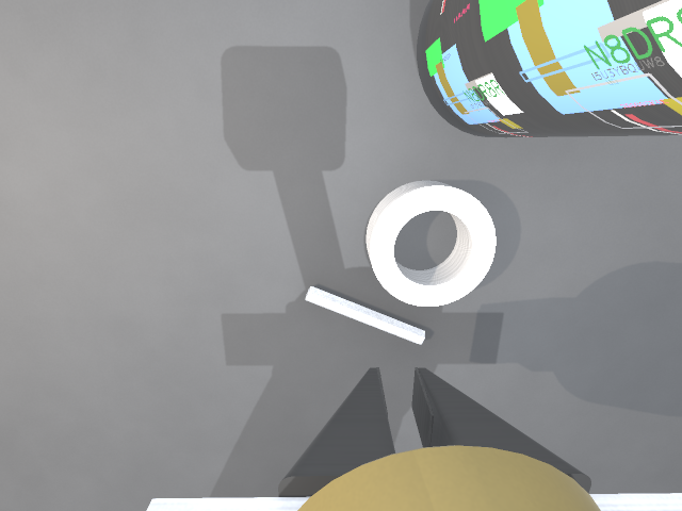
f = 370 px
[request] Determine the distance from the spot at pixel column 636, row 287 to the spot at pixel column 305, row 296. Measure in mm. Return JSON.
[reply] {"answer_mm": 160}
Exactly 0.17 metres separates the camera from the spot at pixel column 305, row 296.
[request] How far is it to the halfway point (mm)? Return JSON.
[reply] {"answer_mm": 85}
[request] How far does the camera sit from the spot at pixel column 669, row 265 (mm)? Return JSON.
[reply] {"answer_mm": 170}
